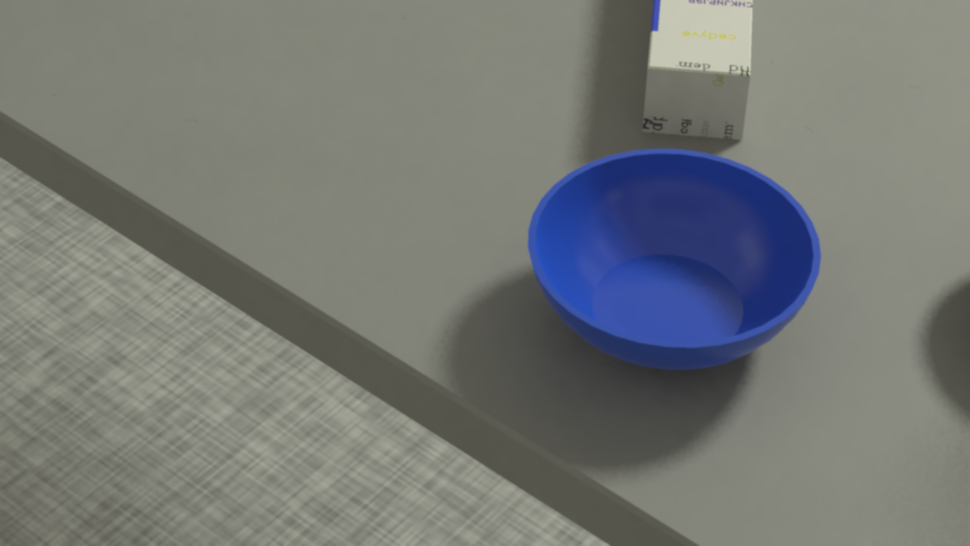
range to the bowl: 895 millimetres
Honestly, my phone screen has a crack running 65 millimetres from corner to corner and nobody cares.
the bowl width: 114 millimetres
